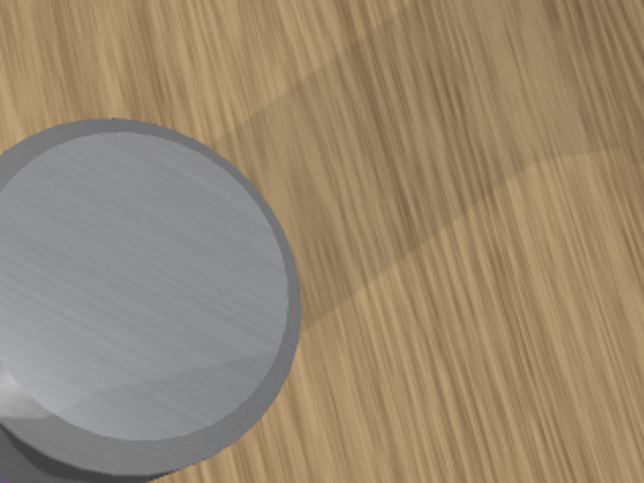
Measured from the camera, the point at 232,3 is 13.1 inches away.
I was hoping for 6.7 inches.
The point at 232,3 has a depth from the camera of 13.1 inches.
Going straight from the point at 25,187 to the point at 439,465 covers 7.9 inches.
